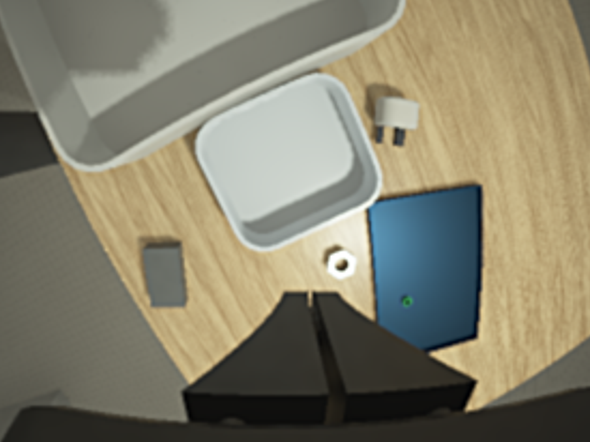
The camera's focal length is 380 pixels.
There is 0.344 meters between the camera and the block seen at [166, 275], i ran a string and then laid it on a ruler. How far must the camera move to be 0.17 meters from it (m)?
0.174 meters
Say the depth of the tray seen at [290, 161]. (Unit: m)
0.35 meters
